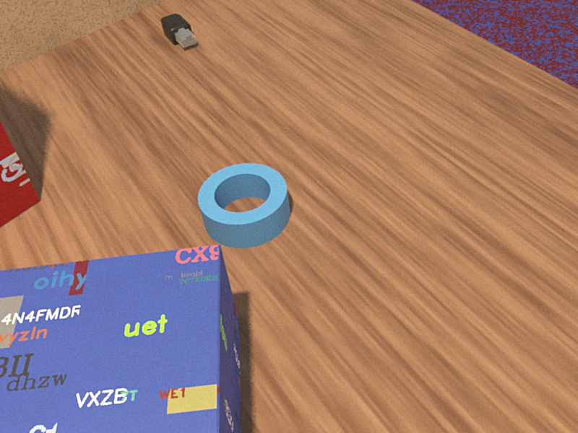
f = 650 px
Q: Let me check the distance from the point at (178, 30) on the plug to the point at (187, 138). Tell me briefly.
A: About 12.9 cm, straight-line.
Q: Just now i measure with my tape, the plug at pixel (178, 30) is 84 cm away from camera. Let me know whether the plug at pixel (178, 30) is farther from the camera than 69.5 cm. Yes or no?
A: Yes.
